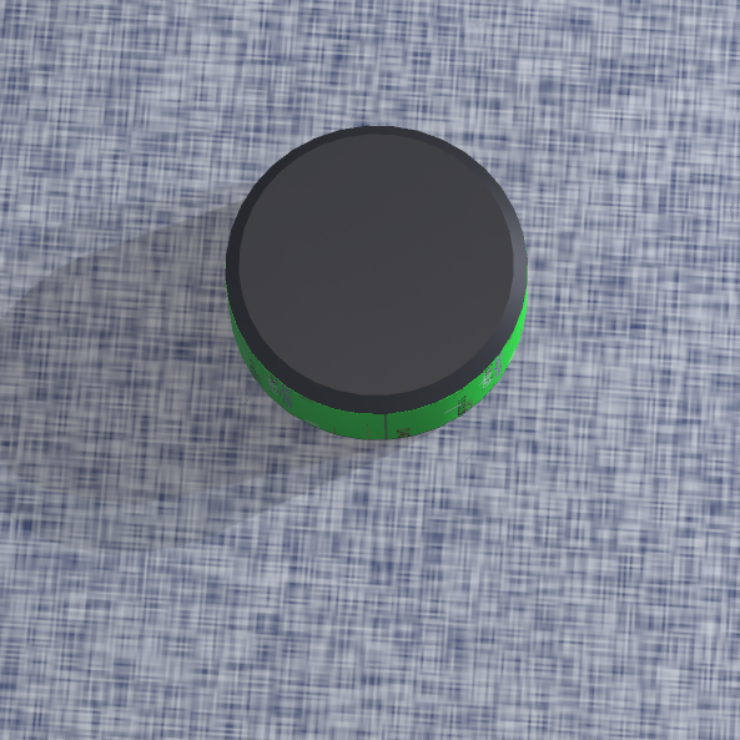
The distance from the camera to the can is 144 cm.
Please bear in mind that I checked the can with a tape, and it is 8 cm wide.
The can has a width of 8 cm.
